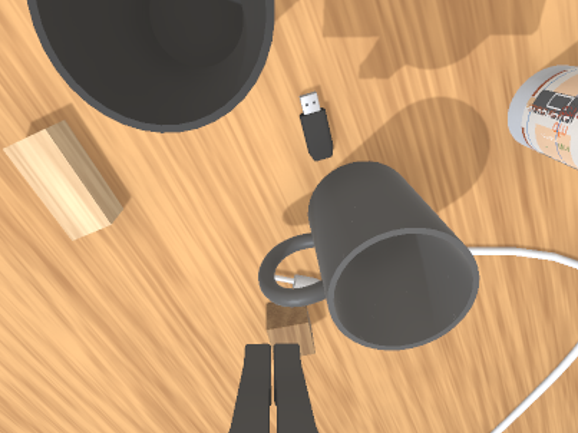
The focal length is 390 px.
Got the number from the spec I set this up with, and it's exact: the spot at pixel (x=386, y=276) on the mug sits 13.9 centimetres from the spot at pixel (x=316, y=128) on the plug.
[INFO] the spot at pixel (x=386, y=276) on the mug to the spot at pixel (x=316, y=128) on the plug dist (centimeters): 13.9
